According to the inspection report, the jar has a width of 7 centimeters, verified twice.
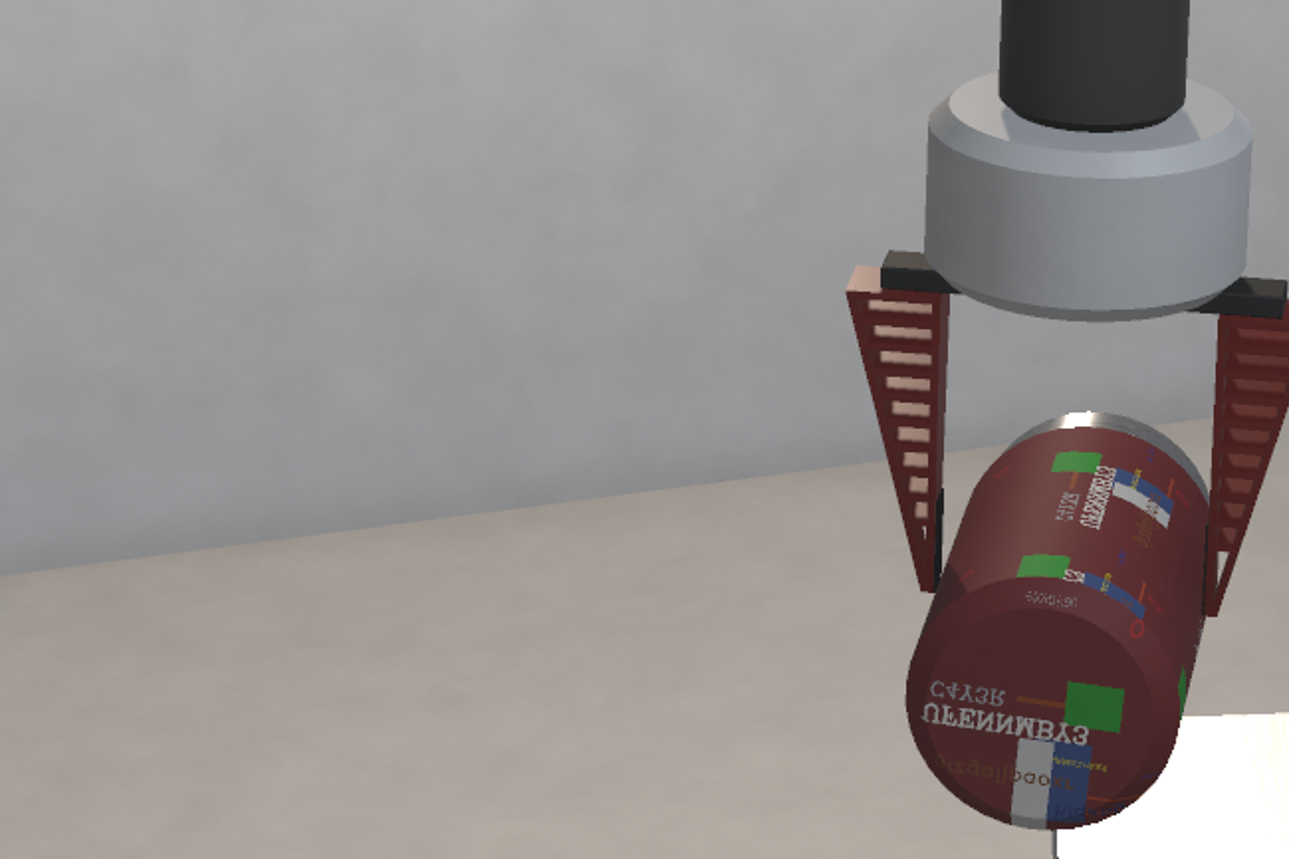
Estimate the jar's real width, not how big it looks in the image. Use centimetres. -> 7 centimeters
